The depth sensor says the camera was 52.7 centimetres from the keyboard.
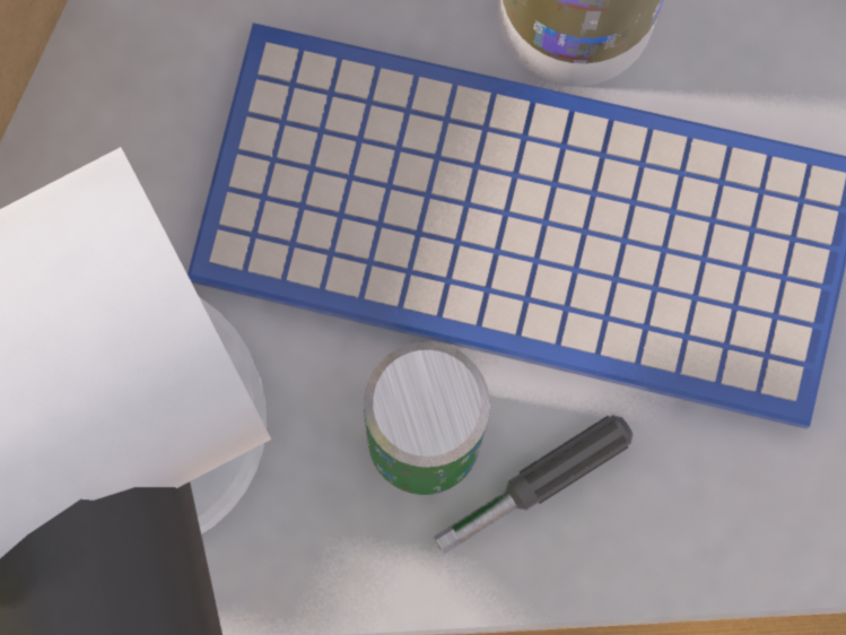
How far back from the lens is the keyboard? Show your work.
Distance from the camera ≈ 52.7 cm (given)
Answer: 52.7 cm
